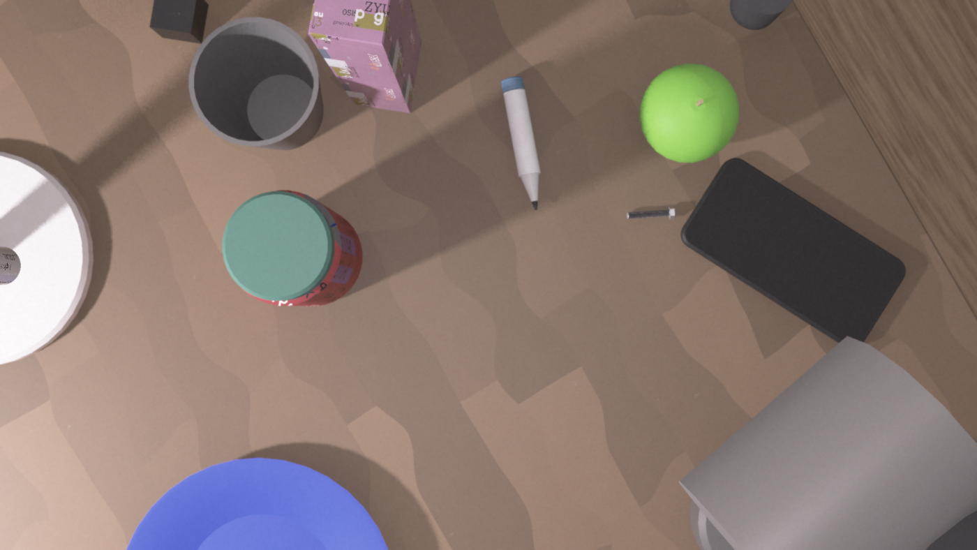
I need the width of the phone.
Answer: 2.7 in.
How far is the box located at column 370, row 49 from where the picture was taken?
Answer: 21.2 in.
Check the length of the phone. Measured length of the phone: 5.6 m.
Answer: 5.6 m can't be right. It looks like about 5.6 in.
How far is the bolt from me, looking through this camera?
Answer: 27.5 in.
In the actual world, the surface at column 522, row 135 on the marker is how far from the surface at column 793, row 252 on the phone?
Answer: 7.7 in.
